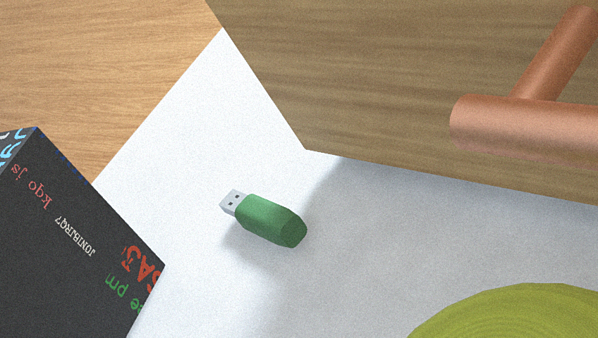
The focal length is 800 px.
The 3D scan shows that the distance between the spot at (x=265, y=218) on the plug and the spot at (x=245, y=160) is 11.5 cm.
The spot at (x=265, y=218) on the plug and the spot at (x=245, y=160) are 11.5 cm apart.
